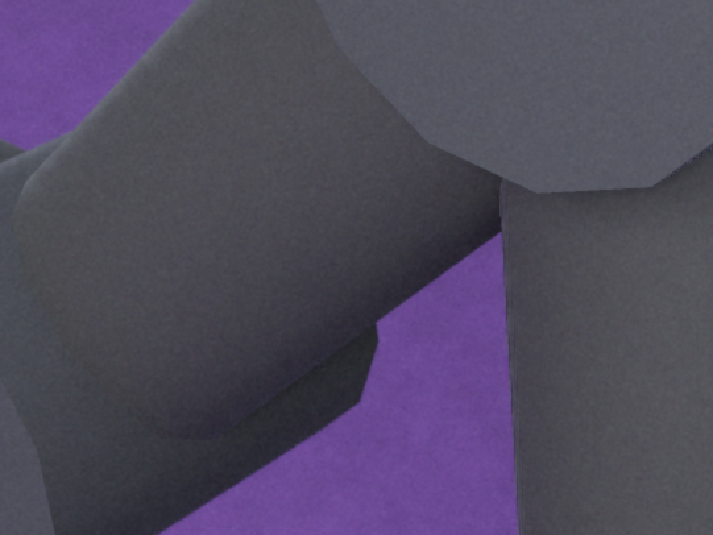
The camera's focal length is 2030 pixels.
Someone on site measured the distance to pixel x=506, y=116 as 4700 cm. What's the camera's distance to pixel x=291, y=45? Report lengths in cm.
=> About 39.4 cm
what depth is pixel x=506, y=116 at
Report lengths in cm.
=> I think there's been a mix-up: it looks like 34.1 cm, not 4700 cm.
